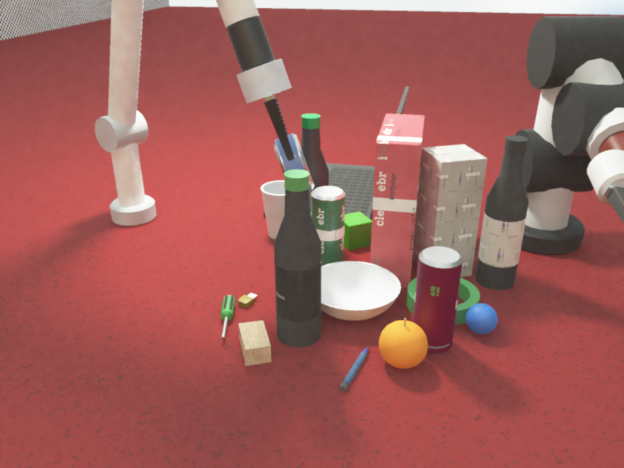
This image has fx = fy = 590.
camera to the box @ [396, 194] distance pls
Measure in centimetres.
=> 84.5
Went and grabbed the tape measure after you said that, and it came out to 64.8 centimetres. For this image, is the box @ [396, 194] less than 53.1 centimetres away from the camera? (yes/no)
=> No.
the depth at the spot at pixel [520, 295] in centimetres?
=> 68.2
